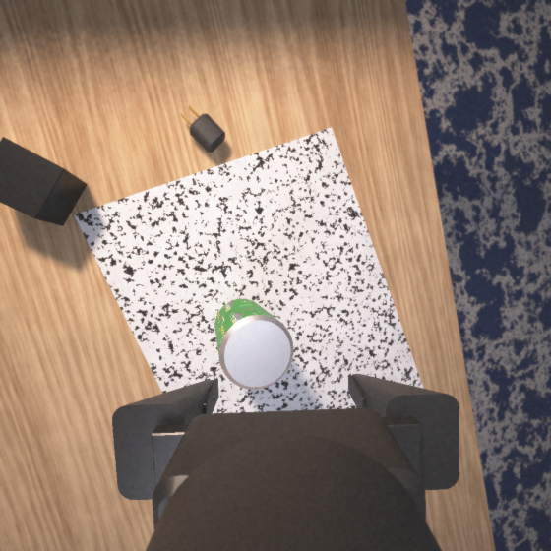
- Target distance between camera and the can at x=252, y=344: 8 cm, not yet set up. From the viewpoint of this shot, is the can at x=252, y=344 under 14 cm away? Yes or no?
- No
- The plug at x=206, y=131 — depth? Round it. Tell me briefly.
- 32 cm from the camera.
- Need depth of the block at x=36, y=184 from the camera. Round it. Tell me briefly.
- Around 26 cm.
